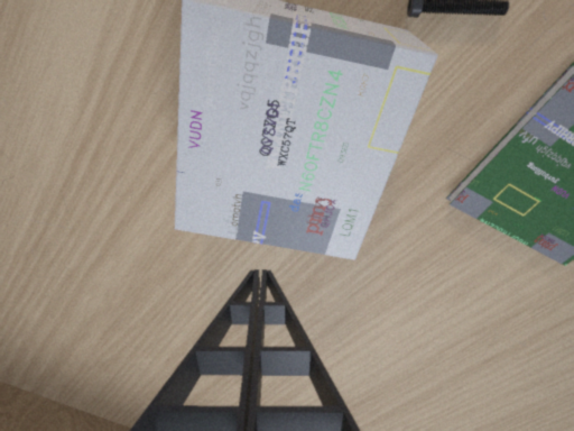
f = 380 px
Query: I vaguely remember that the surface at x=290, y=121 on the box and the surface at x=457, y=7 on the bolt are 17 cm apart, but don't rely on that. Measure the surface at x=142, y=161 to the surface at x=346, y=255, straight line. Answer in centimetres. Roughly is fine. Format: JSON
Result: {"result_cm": 17}
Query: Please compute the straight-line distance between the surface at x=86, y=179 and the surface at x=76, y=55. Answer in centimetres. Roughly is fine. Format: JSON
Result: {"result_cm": 9}
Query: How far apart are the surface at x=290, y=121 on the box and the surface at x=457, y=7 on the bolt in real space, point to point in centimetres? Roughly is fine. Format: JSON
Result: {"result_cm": 12}
